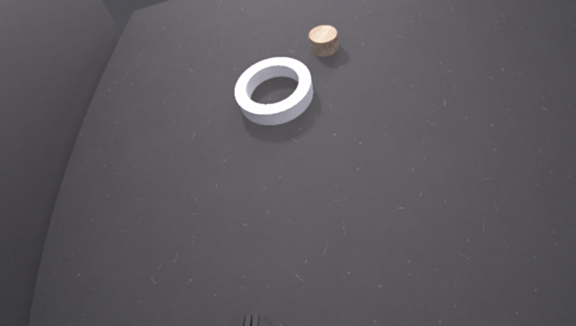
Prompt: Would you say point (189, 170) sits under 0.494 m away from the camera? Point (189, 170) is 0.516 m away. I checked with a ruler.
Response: no

